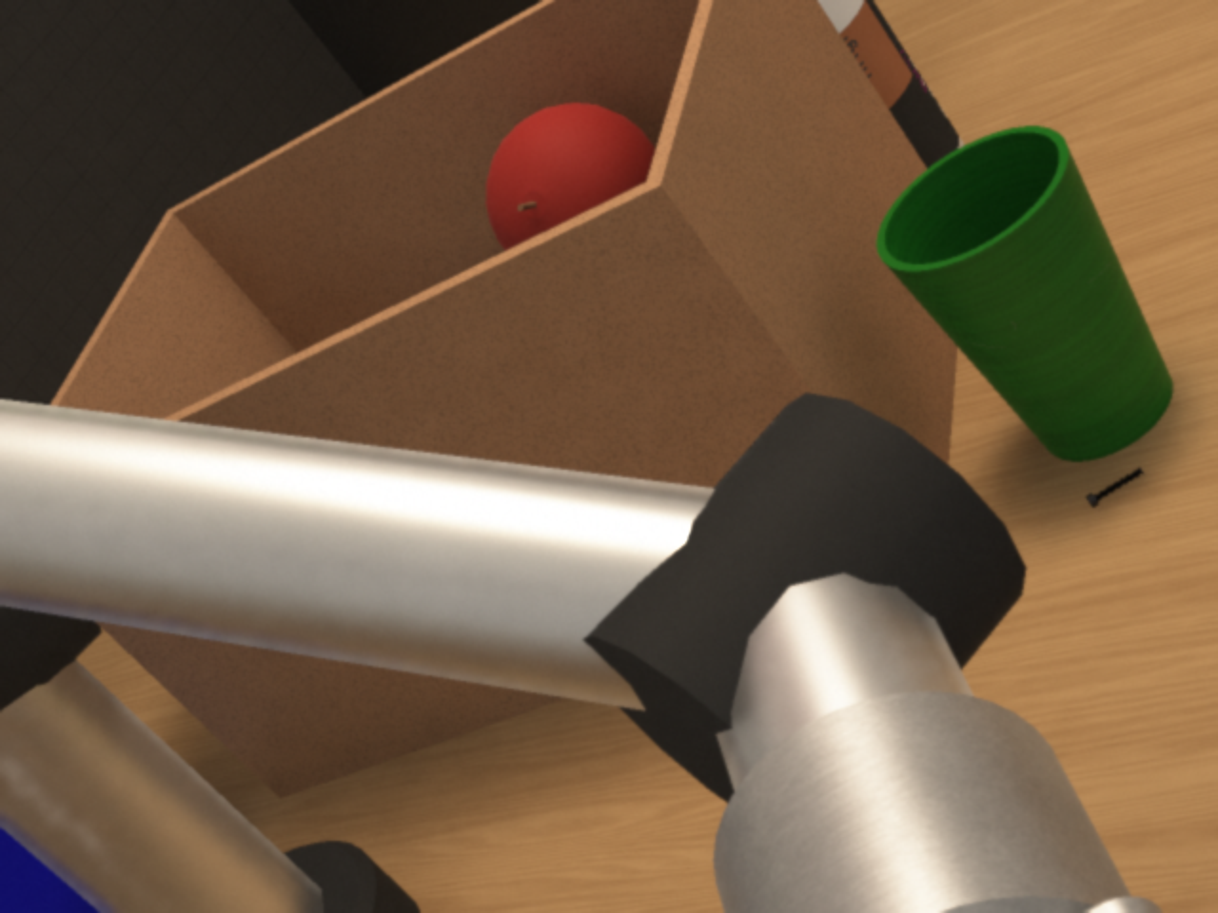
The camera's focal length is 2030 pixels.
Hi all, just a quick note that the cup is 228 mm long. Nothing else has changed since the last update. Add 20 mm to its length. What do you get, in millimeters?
248 mm

